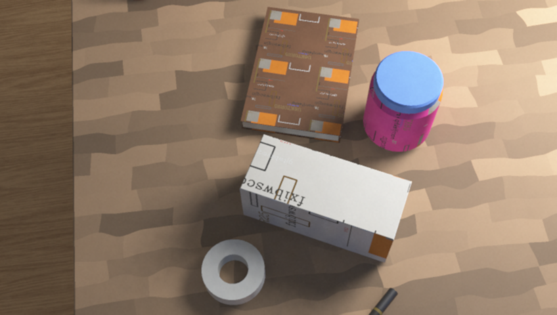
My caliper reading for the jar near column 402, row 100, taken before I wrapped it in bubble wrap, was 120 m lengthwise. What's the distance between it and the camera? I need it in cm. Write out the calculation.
120 m can't be right, so I'll go by the picture.
Real span ≈ 11.6 cm
Endpoints: (386, 149), (418, 52)
Span in the image = √((418 − 386)² + (149 − 52)²) = 102 px
Focal length ≈ 680 px
Distance from the camera = focal length × real span / span in the image = 680 × 11.6 / 102 = 77.3 cm
